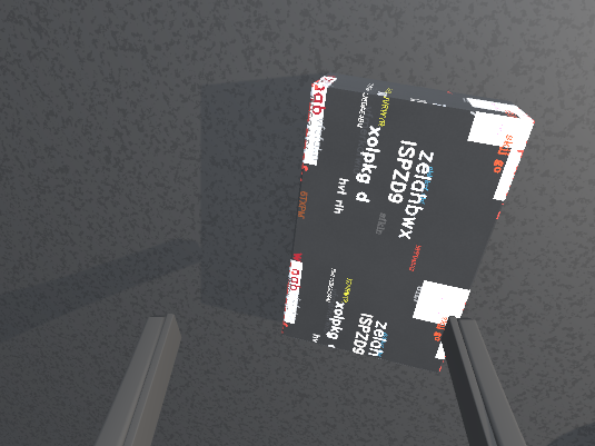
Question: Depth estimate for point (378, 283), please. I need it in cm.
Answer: 17.7 cm

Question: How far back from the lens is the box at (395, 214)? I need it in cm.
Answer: 16.3 cm

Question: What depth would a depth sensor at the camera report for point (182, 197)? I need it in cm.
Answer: 22.9 cm

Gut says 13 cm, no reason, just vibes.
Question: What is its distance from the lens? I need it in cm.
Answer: 22.9 cm

